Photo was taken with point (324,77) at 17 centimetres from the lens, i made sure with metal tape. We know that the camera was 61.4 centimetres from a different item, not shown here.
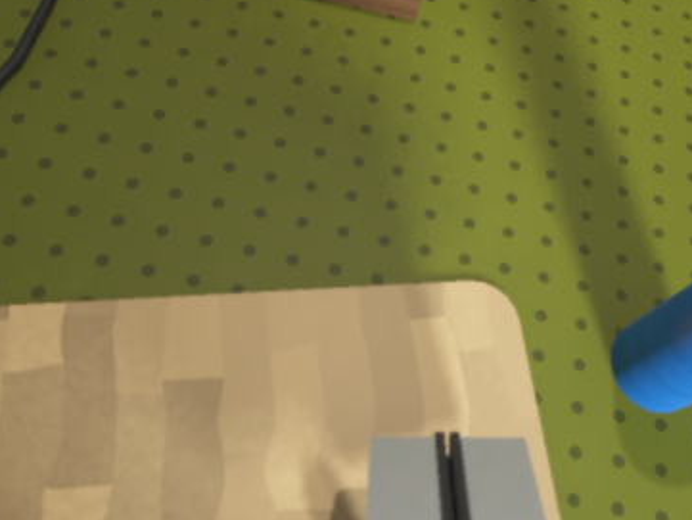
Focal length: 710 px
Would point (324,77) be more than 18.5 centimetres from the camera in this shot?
No
